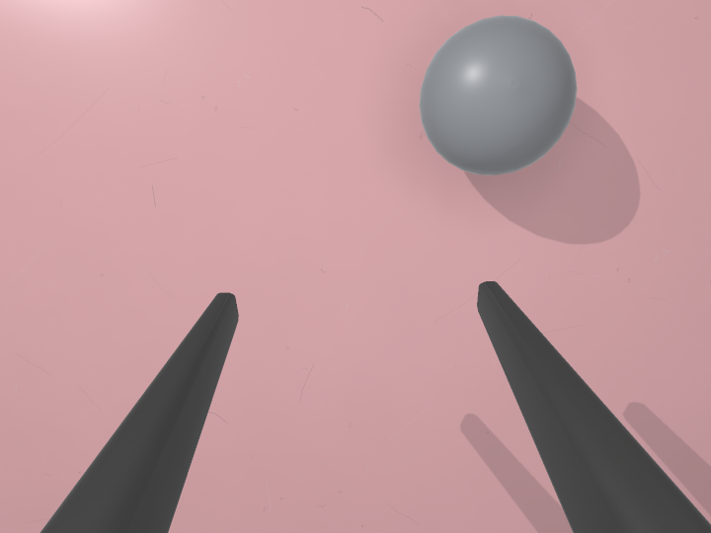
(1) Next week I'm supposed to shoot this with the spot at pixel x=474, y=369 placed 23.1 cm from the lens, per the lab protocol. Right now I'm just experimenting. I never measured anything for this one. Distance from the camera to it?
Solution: I'd say 26.6 cm.
